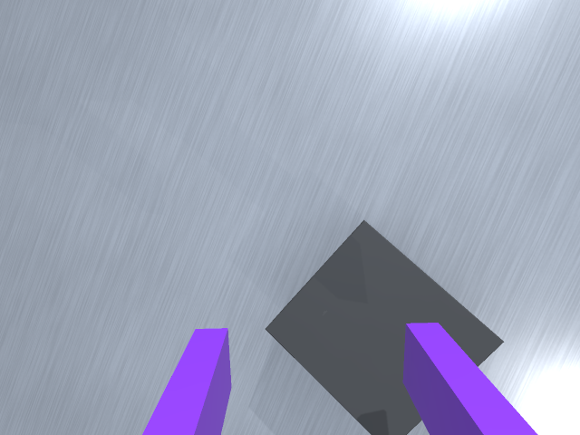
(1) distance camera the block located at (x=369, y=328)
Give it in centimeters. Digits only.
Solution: 11
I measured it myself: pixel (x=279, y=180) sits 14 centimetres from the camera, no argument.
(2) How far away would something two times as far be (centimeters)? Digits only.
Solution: 28
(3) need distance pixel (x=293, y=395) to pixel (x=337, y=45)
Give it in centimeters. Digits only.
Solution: 14
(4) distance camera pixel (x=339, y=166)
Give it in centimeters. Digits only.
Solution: 14
